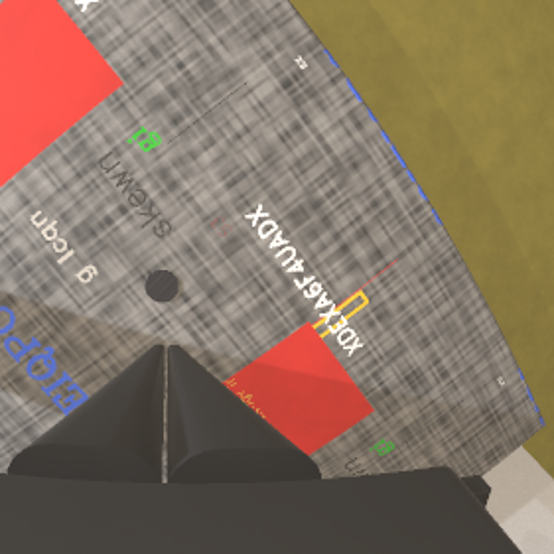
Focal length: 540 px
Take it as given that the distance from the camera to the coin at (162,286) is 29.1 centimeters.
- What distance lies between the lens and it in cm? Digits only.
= 29.1
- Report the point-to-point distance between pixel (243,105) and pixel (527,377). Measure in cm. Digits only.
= 104.2
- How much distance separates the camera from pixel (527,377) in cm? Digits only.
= 109
